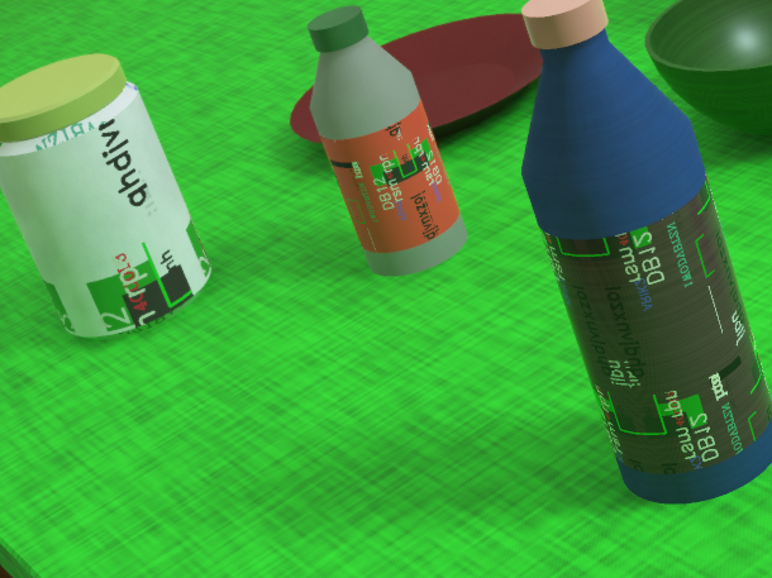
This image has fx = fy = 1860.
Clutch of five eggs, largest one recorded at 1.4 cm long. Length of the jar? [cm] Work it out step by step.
Depth: about 103.8 cm
Edges: (38, 68), (149, 327)
Size in the image = sqrt((149 - 38)^2 + (327 - 68)^2) = 282 px
True size = depth * size in the image / focal length = 103.8 * 282 / 1860 = 15.7 cm
